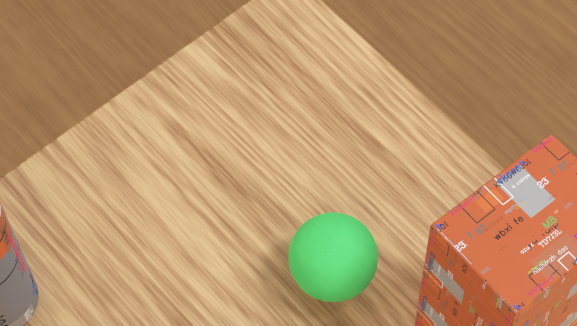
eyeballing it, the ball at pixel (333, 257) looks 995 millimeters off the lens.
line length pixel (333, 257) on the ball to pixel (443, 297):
93 millimeters
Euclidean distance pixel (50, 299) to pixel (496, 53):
971 millimeters
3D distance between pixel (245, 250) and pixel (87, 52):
898 millimeters
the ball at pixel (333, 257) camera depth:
858 millimeters
